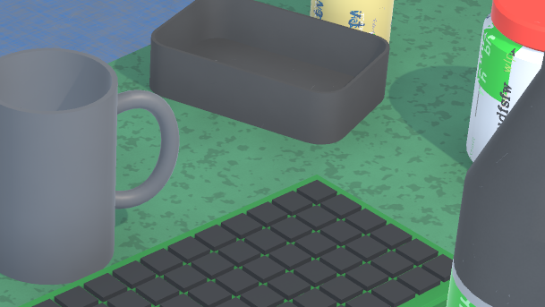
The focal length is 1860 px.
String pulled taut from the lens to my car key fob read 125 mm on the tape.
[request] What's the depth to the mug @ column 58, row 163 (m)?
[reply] 0.938 metres or so.
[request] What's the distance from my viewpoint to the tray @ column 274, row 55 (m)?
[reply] Roughly 1.208 metres from the viewpoint.
